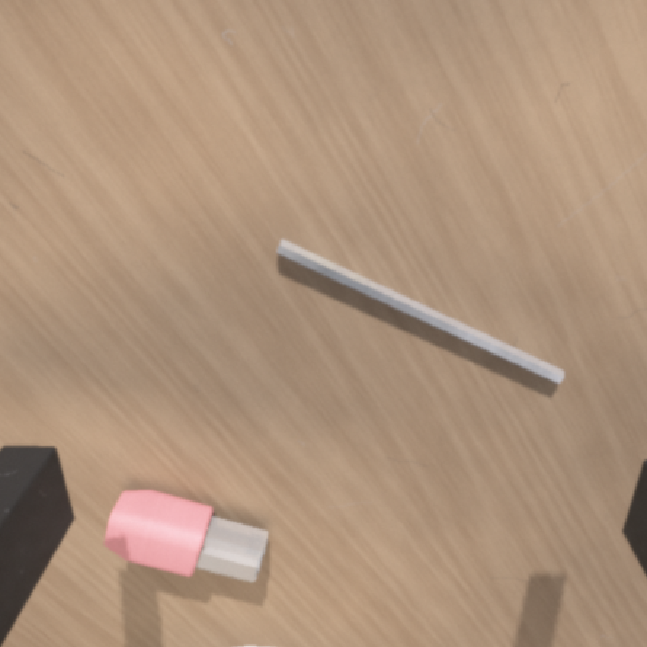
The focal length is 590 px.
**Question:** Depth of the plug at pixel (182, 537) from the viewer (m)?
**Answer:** Roughly 0.14 meters

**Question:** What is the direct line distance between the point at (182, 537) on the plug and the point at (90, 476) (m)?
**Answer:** Roughly 0.03 meters

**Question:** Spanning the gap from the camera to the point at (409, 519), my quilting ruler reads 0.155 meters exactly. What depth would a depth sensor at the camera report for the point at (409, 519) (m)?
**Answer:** 0.155 meters

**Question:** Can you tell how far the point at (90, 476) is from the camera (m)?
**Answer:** Roughly 0.156 meters

